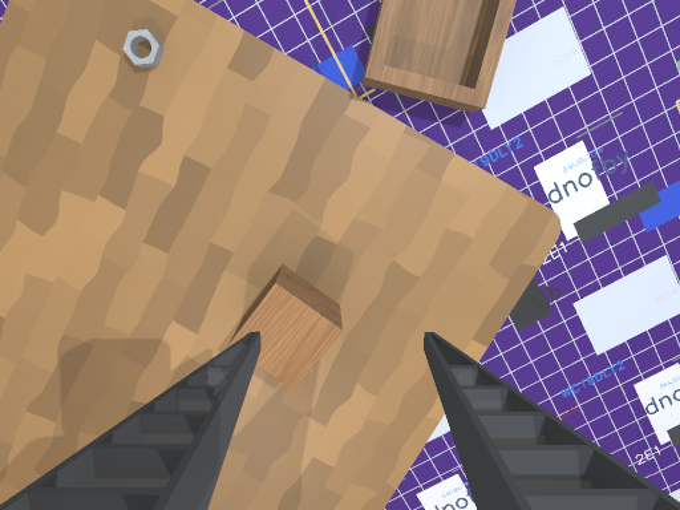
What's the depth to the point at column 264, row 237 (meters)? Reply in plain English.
About 0.272 m from the camera.
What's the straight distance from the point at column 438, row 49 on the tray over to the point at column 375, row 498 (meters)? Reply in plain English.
My estimate is 0.275 m.
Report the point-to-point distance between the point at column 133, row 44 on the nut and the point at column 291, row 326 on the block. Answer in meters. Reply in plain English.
It comes to 0.165 m.
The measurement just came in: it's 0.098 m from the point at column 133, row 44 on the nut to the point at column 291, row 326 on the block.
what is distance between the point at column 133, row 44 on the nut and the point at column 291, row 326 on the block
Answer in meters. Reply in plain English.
Using the given value, 0.098 m.
